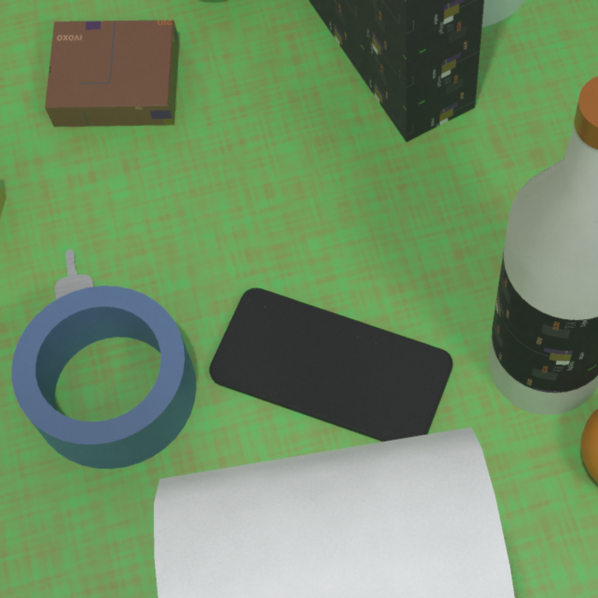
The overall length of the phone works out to 14.7 cm.
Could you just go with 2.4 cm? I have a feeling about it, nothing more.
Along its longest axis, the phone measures 14.7 cm.
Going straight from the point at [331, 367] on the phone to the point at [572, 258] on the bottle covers 23.8 cm.
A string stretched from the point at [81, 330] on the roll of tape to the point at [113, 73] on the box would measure 19.5 cm.
